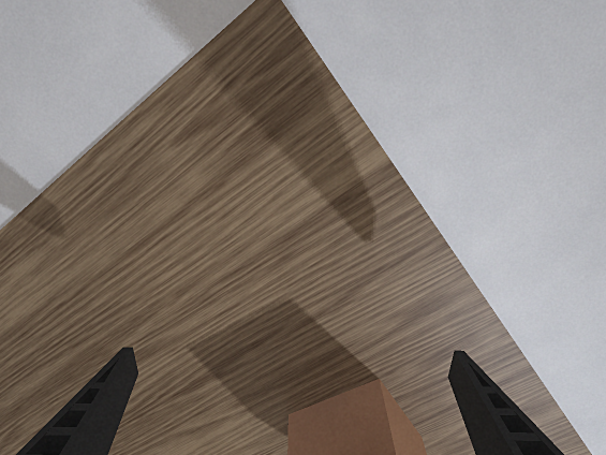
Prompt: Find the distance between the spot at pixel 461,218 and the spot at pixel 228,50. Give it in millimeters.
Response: About 90 millimetres, straight-line.

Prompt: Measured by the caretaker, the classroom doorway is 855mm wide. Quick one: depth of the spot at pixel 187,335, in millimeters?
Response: 160 millimetres.

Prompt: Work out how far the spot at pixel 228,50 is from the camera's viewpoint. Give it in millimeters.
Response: It's about 110 millimetres away.

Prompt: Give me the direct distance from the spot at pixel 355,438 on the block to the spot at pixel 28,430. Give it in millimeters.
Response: About 152 millimetres.

